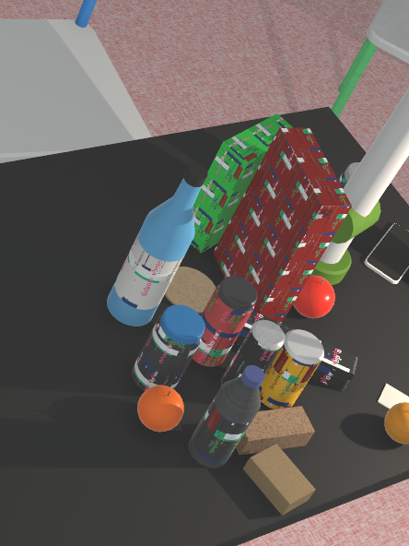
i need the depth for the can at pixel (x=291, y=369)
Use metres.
2.31 m
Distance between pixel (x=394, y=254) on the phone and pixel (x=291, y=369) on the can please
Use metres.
0.49 m
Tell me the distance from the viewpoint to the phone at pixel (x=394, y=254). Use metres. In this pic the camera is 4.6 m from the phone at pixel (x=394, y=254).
4.6 m
